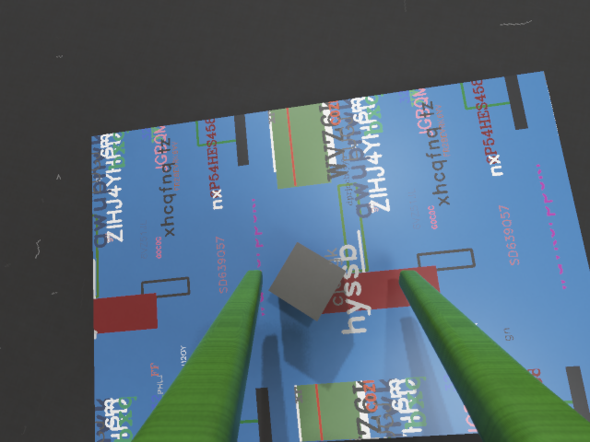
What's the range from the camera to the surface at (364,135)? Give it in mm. ~151 mm
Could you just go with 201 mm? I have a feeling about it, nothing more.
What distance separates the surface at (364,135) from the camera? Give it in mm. ~151 mm
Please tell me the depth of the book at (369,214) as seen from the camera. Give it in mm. ~146 mm
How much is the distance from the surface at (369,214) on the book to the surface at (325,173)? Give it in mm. ~29 mm
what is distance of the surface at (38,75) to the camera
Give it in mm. ~209 mm
